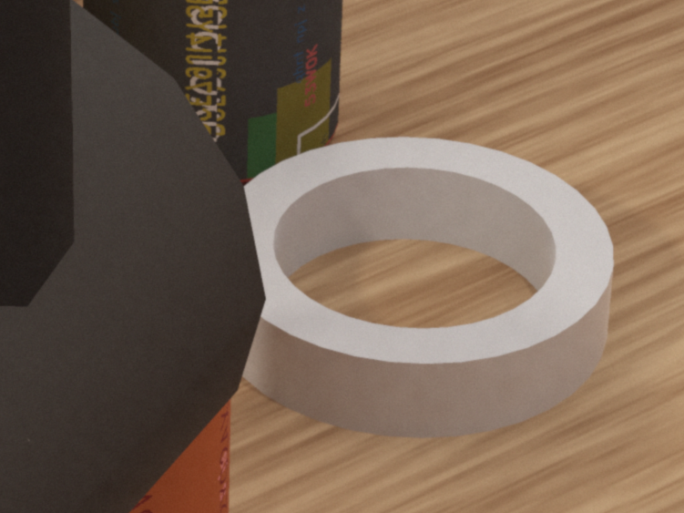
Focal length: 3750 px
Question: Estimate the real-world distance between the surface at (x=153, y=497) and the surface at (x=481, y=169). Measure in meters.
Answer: About 0.212 m.

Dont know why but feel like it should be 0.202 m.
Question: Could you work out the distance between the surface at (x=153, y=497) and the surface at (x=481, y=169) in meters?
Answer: About 0.212 m.

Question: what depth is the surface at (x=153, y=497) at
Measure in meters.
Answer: About 0.859 m.

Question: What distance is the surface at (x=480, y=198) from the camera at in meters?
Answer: About 1.037 m.

